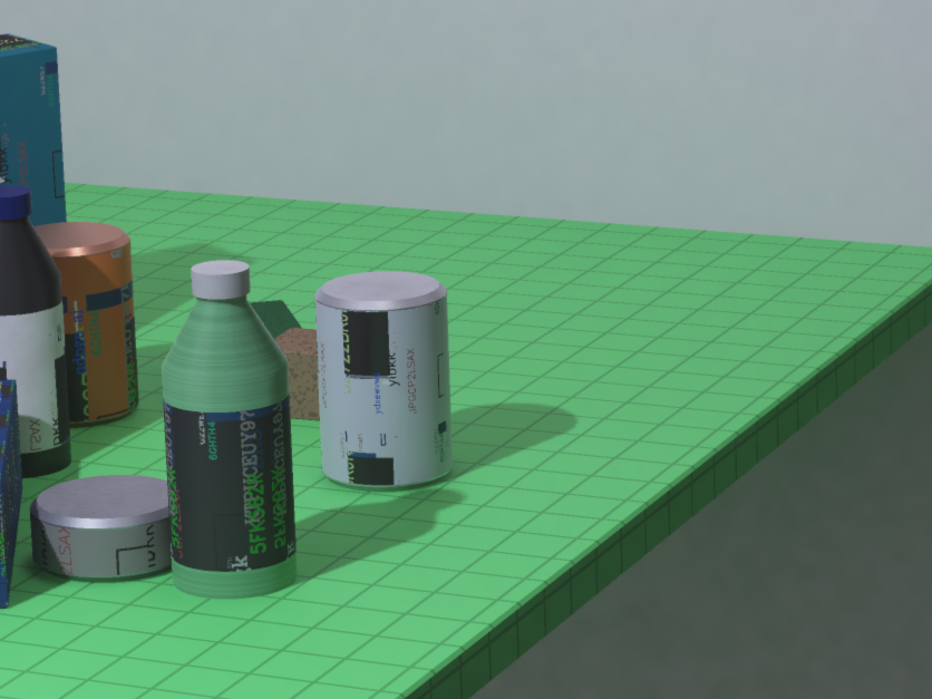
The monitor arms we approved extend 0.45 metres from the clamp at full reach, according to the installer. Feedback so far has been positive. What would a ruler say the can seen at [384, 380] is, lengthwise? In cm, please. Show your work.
Distance from the camera ≈ 225.8 cm
Opposite edges: (379, 271), (388, 490)
Size in the image = √((388 − 379)² + (490 − 271)²) = 219 px
Focal length ≈ 4040 px
Actual size = distance from the camera × size in the image ÷ focal length = 225.8 × 219 ÷ 4040 = 12.2 cm
